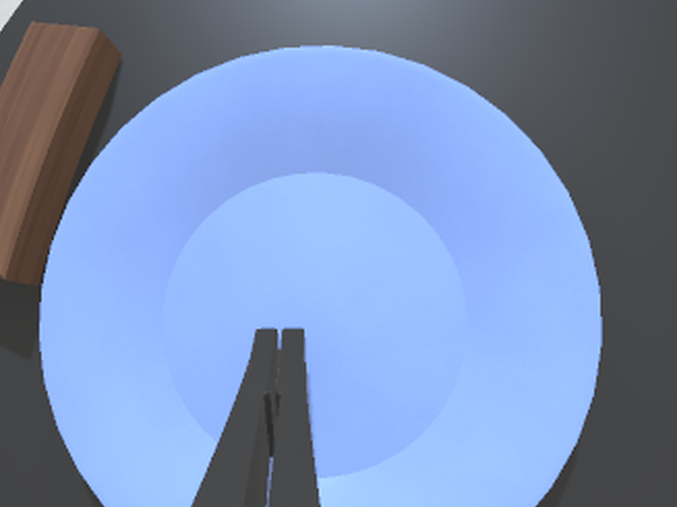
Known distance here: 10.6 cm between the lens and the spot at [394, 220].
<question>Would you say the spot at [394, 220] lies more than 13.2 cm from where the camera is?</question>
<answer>No</answer>
